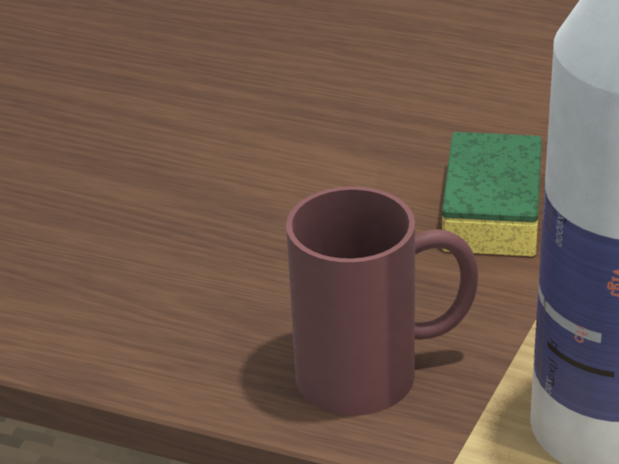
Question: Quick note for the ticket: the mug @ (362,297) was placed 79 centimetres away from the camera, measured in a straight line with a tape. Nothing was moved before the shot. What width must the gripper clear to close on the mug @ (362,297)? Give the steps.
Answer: Depth = 79.0 cm, as given
Edges: (291, 304), (475, 293)
Apparent span = √((475 − 291)² + (304 − 293)²) = 184 px
Focal length ≈ 1600 px
Physical span = depth × apparent span ÷ focal length = 79.0 × 184 ÷ 1600 = 9.1 cm
